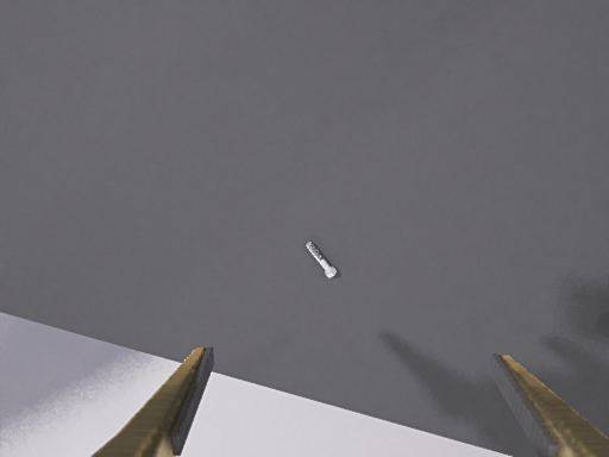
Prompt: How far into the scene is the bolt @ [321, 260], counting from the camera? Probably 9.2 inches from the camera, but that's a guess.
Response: roughly 7.5 inches

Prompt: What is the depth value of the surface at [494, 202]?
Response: roughly 6.7 inches

